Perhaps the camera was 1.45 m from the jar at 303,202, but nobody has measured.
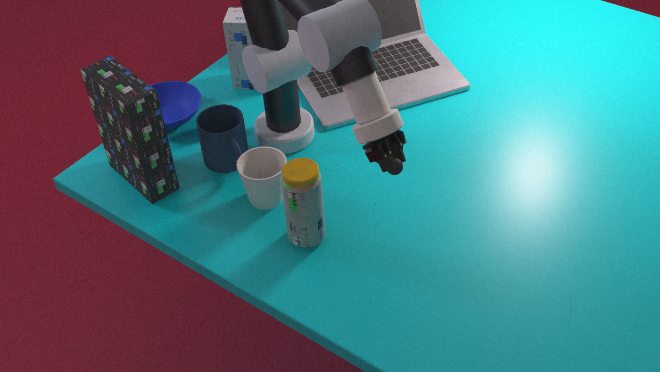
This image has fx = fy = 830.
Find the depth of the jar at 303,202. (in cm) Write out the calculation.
True size ≈ 6.3 cm
Endpoints: (283, 204), (322, 201)
Size in pixels = √((322 - 283)² + (204 - 201)²) = 39 px
Depth = focal length · true size / size in pixels = 830 · 6.3 / 39 = 134.1 cm
